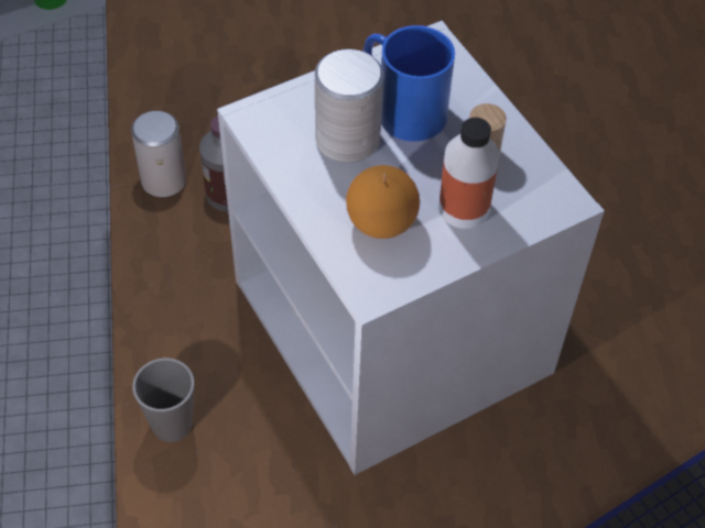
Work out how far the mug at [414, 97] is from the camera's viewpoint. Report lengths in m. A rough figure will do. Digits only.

1.3

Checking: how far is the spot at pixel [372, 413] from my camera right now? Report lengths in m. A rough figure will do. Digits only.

1.4

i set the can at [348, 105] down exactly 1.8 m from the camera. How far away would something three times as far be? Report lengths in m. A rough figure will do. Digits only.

5.4

